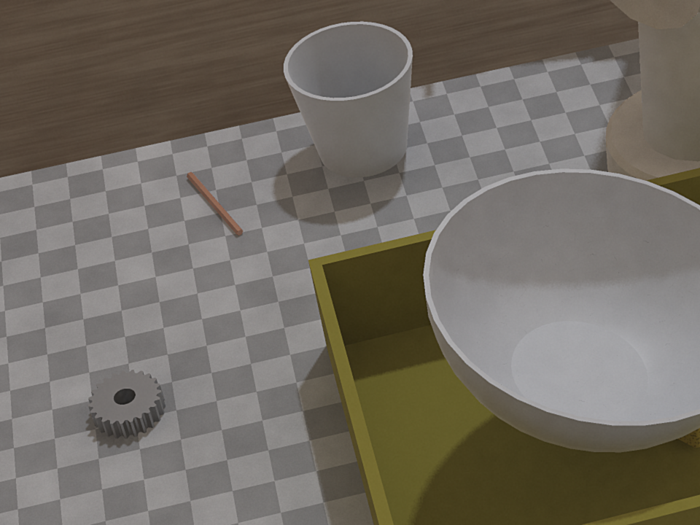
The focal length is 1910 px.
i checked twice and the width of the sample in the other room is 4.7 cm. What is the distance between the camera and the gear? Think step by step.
True size: about 4.5 cm
Edge pixels: (92, 415), (162, 392)
Size in pixels = sqrt((162 - 92)^2 + (415 - 392)^2) = 74 px
Depth = focal length * true size / size in pixels = 1910 * 4.5 / 74 = 116.1 cm
